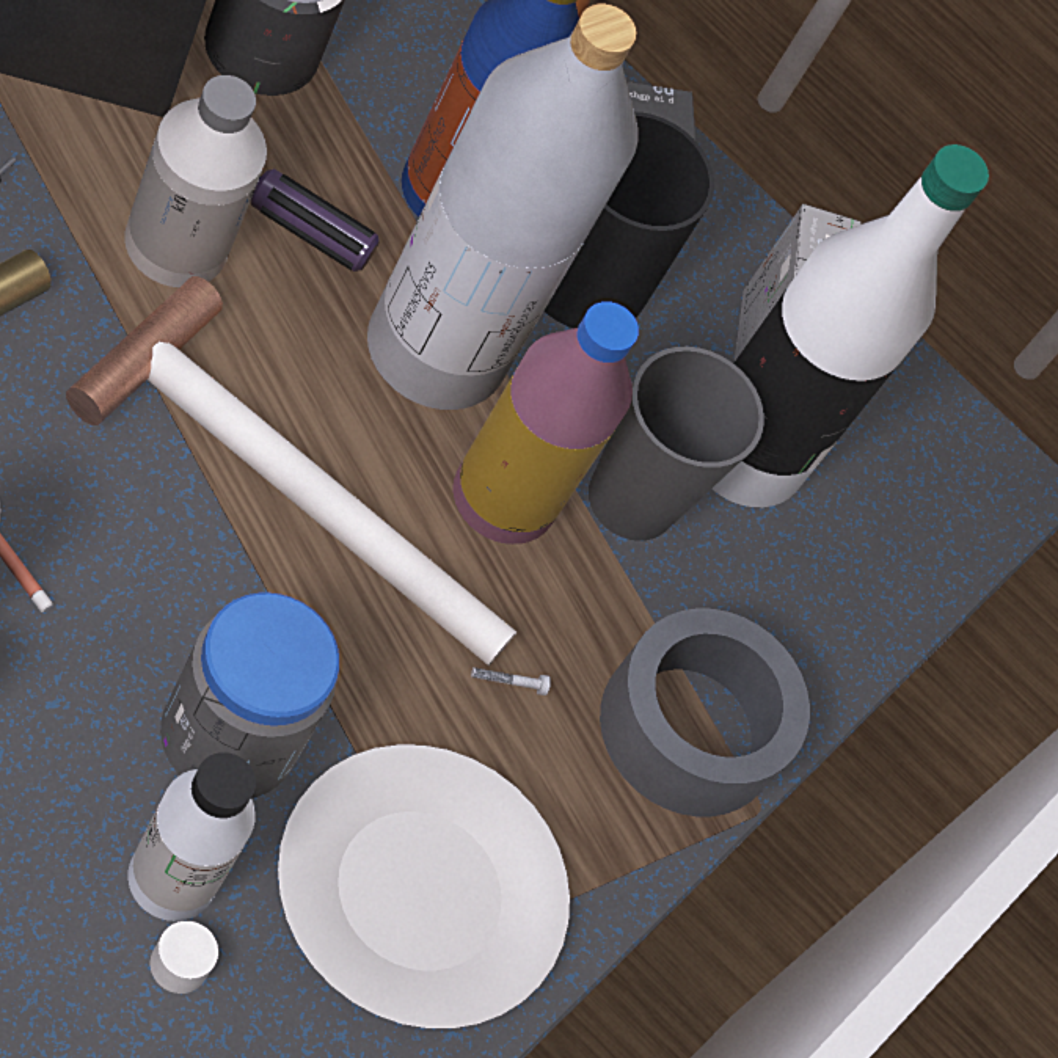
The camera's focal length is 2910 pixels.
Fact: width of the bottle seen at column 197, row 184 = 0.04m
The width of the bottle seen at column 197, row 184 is 0.04m.
